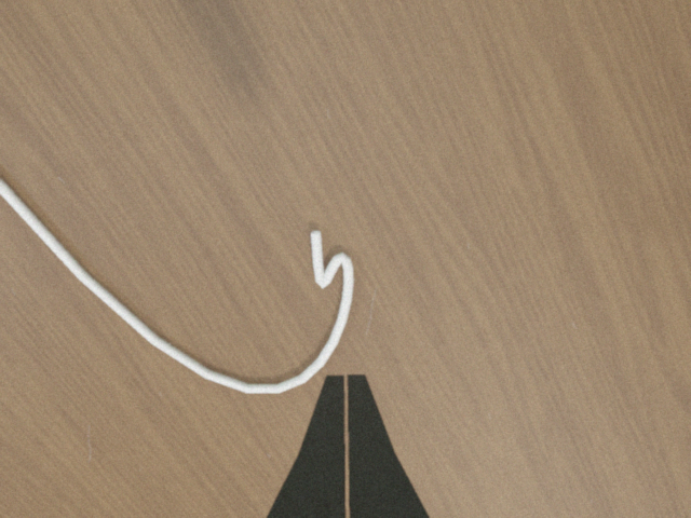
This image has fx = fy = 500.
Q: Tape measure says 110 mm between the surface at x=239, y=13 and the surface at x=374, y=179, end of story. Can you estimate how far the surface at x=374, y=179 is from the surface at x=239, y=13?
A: 110 mm
